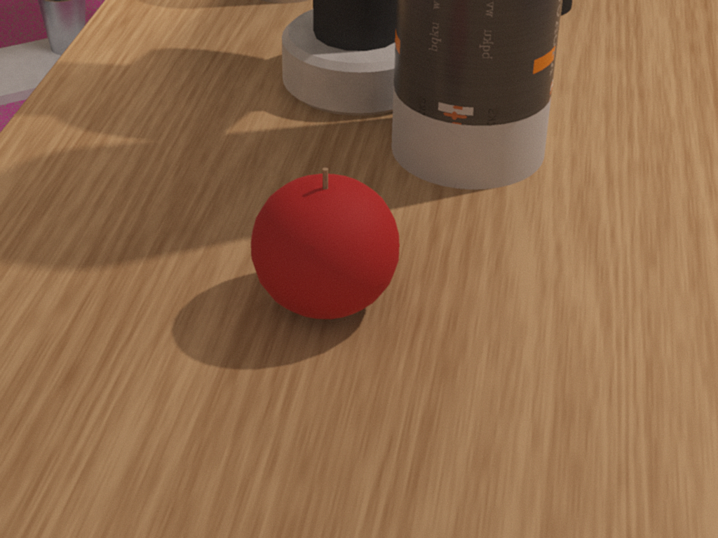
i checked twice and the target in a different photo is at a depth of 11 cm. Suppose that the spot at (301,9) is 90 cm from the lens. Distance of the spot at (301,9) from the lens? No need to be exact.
90 cm.
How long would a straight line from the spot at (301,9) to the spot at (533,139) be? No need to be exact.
26 cm.
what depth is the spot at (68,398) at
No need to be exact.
57 cm.
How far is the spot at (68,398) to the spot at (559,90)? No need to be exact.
39 cm.
